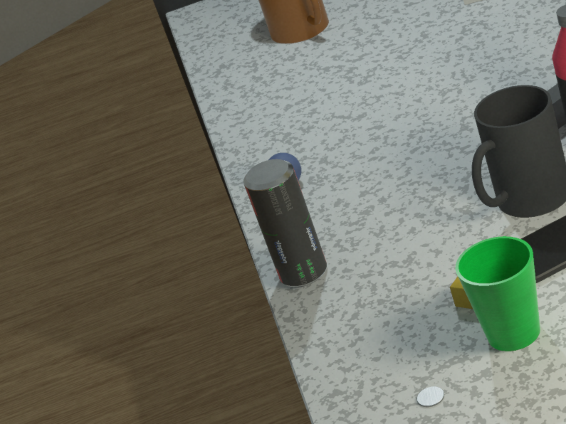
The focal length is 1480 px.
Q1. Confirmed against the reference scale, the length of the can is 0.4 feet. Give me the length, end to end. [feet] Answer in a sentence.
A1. The span of the can along its longest direction is 0.4 feet.

